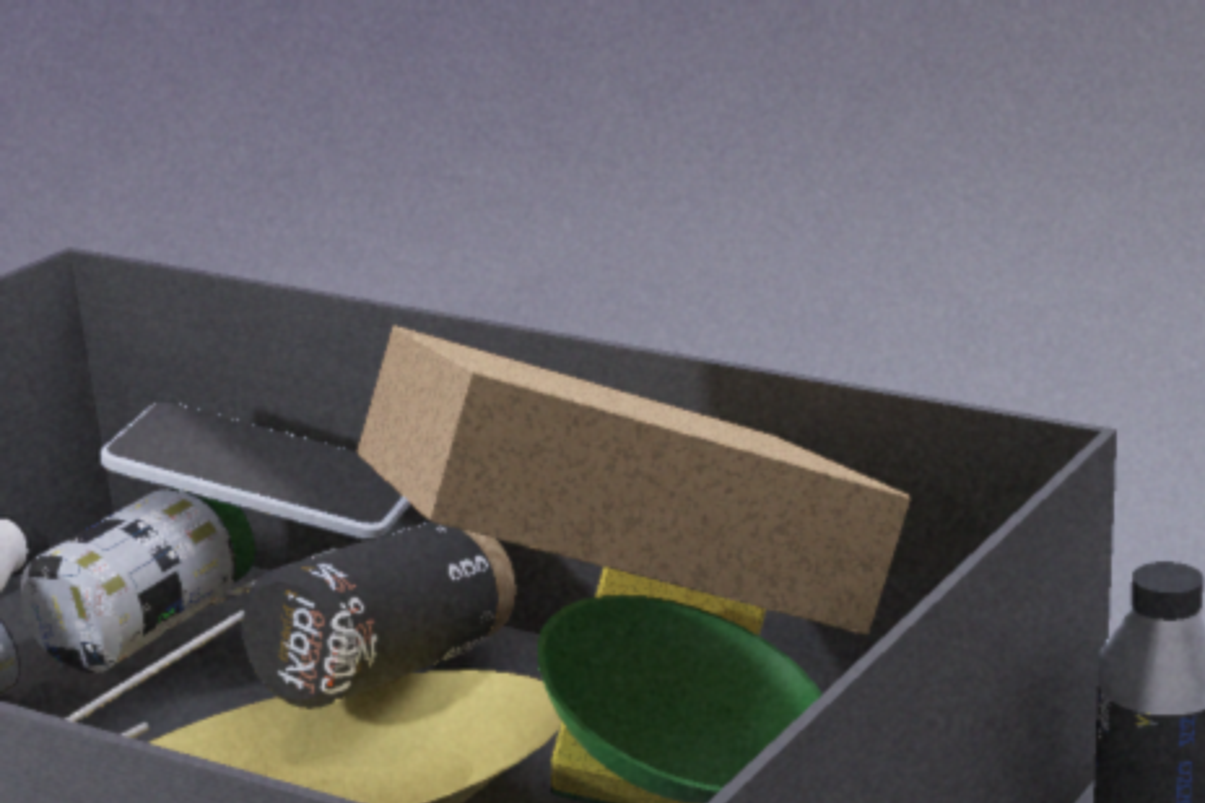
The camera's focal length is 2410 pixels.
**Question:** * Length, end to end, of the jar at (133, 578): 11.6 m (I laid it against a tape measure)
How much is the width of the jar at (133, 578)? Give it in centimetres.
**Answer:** 5.9 cm

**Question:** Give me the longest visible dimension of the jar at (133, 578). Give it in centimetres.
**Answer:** 11.6 m can't be right. It looks like about 11.6 cm.

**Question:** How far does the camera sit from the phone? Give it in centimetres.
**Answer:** 117.4 cm

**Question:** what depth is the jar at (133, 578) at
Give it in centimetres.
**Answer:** 113.3 cm

